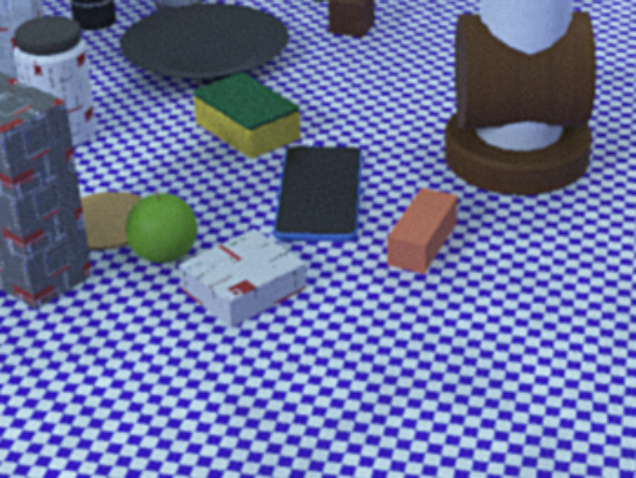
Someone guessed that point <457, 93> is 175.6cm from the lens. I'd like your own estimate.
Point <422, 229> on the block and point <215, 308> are 19.5cm apart.
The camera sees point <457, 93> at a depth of 129.4cm.
